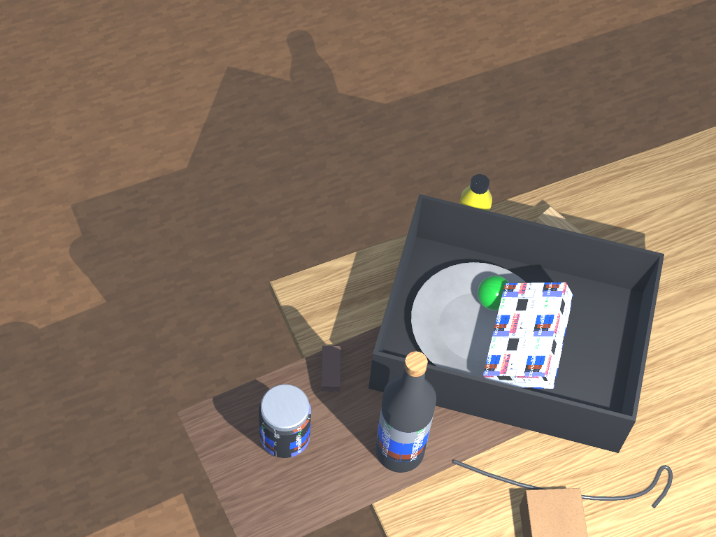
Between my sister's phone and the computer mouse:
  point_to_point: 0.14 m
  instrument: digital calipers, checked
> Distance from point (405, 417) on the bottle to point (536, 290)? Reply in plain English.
Roughly 0.35 m.
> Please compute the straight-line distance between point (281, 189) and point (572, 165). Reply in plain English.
About 0.73 m apart.
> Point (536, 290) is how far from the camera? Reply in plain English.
I'd say 2.11 m.
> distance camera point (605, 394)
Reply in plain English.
Close to 2.13 m.
